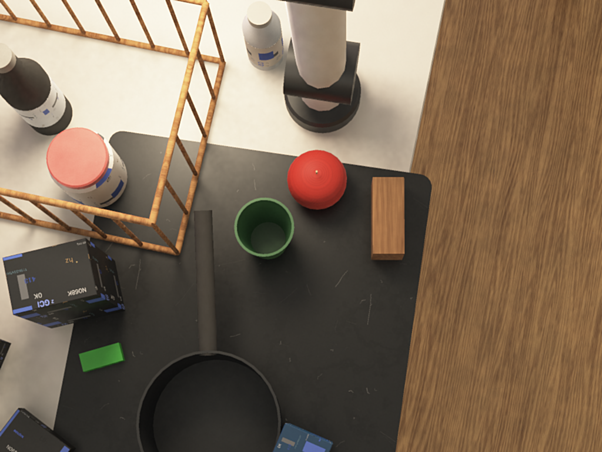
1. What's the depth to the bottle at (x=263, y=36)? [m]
About 1.34 metres.
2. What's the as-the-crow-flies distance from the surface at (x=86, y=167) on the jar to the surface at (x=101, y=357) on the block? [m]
That's roughly 0.24 metres.
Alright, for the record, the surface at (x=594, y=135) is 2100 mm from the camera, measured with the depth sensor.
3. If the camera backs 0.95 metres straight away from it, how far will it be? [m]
Going by the figure you gave, it's 3.05 metres.
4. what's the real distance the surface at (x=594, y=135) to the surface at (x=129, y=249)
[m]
Straight line: 1.07 metres.
